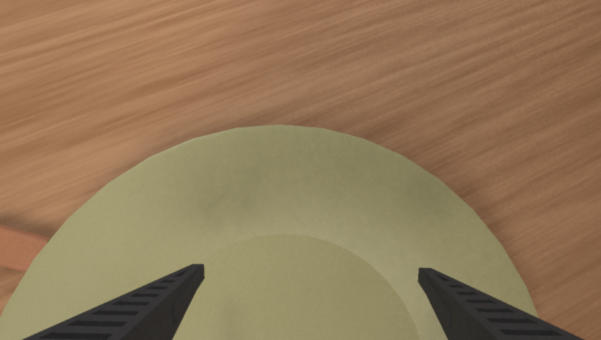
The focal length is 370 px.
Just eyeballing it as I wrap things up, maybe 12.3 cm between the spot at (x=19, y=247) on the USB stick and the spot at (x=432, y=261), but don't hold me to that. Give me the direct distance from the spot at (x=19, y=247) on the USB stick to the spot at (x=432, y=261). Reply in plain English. Taking depth into account, the spot at (x=19, y=247) on the USB stick and the spot at (x=432, y=261) are 19.2 cm apart.
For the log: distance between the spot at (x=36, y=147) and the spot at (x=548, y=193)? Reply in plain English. Measured in 3D, the distance from the spot at (x=36, y=147) to the spot at (x=548, y=193) is 27.3 cm.
